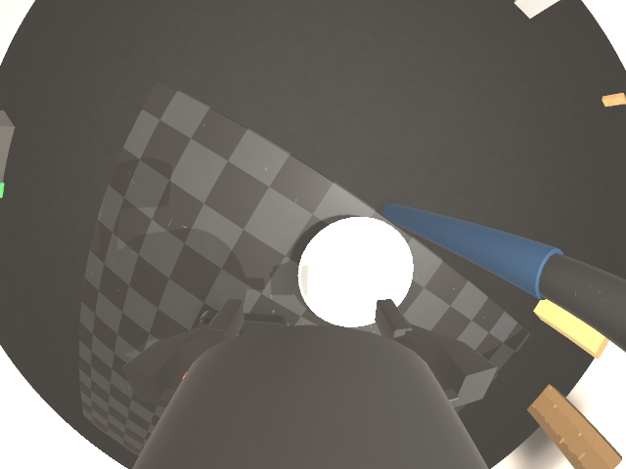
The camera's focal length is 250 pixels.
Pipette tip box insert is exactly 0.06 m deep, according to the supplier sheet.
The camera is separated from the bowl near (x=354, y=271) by 0.28 m.
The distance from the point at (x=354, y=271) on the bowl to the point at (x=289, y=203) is 0.11 m.
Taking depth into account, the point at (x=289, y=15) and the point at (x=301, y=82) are 0.44 m apart.
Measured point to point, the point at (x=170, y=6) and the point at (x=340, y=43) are 1.11 m apart.
